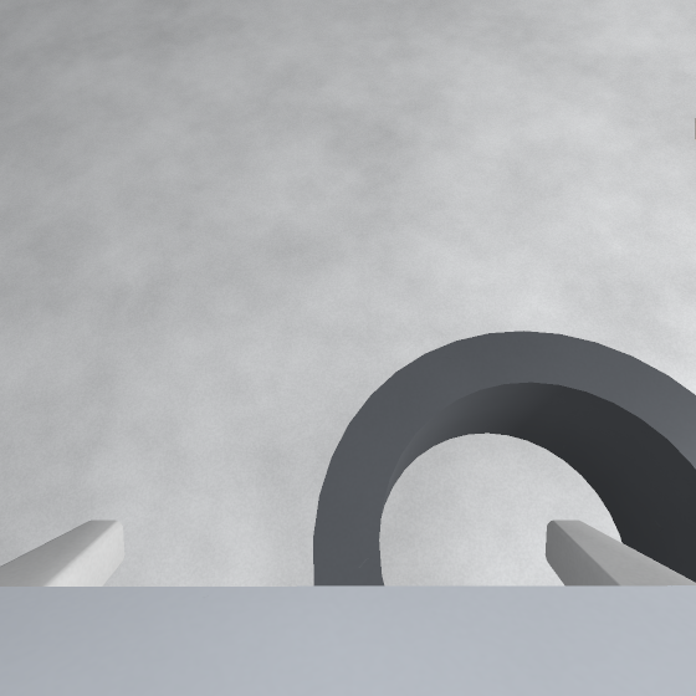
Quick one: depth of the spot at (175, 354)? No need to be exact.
around 7 inches
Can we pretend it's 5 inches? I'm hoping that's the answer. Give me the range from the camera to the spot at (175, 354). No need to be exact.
around 7 inches
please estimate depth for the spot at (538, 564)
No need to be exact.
around 5 inches
